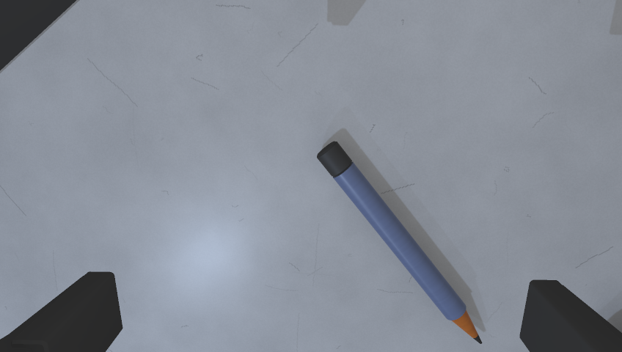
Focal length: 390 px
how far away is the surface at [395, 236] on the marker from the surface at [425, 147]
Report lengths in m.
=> 0.049m
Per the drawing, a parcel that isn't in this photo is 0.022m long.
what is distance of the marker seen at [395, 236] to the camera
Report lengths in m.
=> 0.201m
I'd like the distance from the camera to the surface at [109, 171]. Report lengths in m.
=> 0.217m
